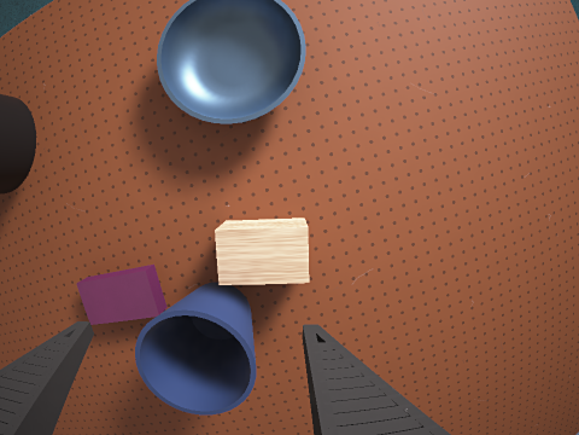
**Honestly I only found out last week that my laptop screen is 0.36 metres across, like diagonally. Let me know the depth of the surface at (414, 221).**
0.241 metres.

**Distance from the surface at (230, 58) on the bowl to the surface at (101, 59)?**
0.103 metres.

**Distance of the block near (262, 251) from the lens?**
0.204 metres.

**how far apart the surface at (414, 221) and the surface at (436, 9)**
0.164 metres.

